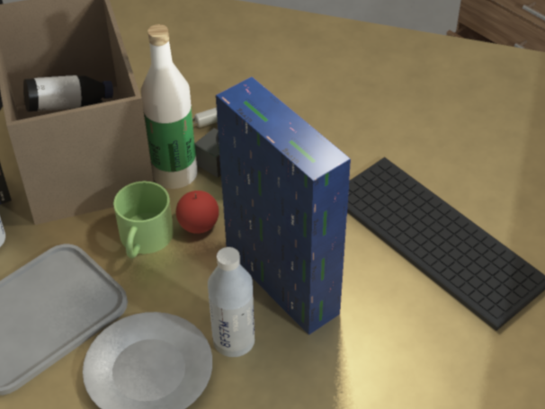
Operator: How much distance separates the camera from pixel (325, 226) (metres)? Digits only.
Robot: 1.3
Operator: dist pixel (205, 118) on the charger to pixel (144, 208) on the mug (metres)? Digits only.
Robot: 0.23
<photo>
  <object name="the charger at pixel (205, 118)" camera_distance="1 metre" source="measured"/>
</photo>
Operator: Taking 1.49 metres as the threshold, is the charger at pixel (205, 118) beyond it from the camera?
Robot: no
